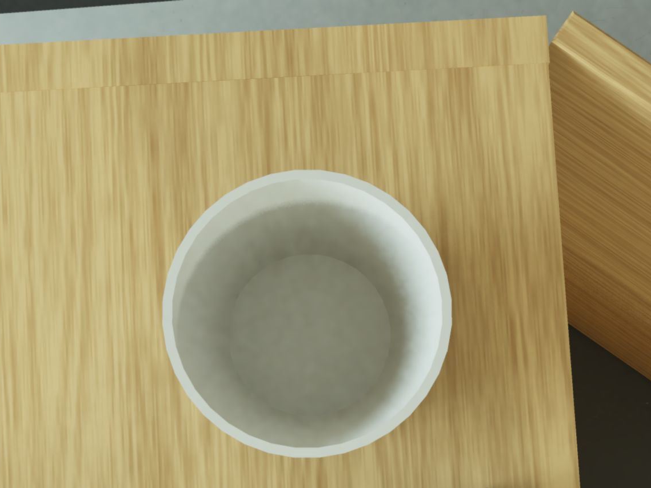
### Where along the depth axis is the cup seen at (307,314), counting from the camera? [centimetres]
63.1

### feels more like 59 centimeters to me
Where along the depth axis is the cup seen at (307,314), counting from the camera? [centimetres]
63.1

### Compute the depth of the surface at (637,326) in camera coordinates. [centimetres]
101.2

